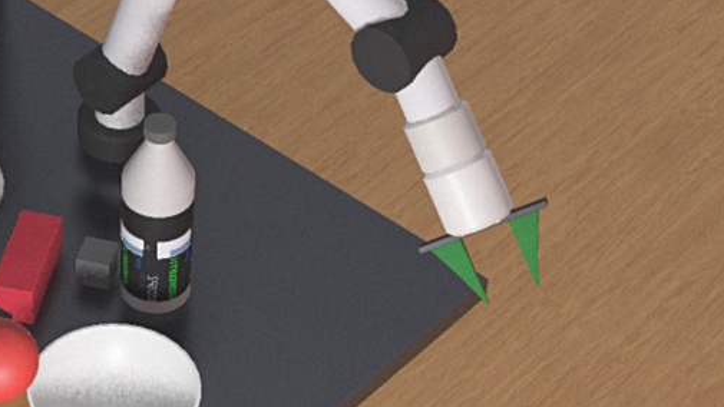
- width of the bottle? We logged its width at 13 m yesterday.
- Roughly 0.07 m. The 13 m figure must have the wrong number or unit.
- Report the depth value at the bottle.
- About 2.08 m.
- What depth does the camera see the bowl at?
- Roughly 2.06 m from the viewpoint.
